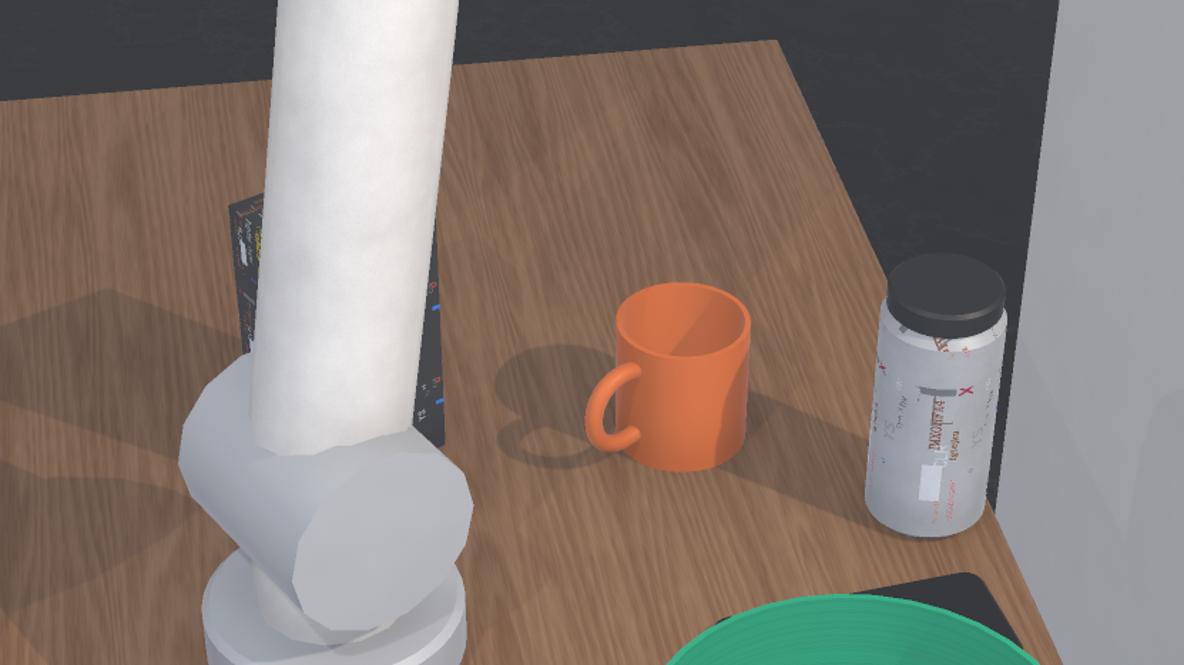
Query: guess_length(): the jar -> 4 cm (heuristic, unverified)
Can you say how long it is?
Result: About 16 cm.
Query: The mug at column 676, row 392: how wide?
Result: About 8 cm.
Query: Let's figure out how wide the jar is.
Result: About 7 cm.
